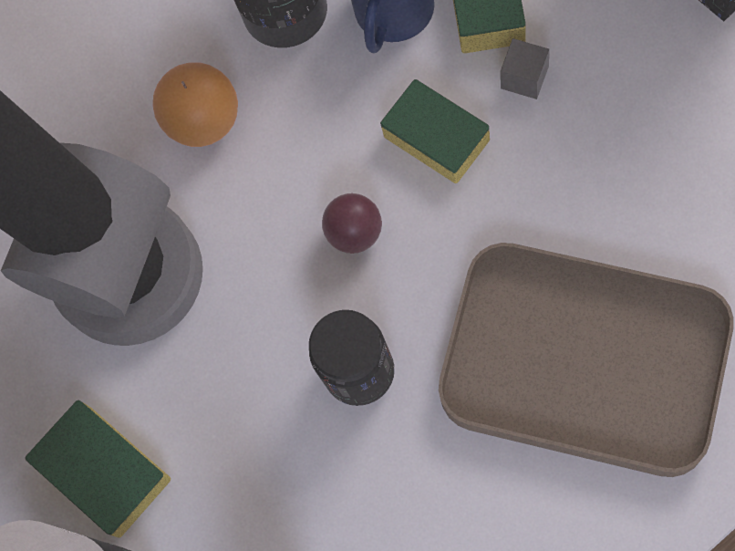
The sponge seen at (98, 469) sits 111.9 cm from the camera.
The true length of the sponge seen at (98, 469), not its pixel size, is 11.5 cm.
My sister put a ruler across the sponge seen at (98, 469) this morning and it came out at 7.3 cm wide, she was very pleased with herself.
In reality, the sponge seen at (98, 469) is 7.3 cm wide.
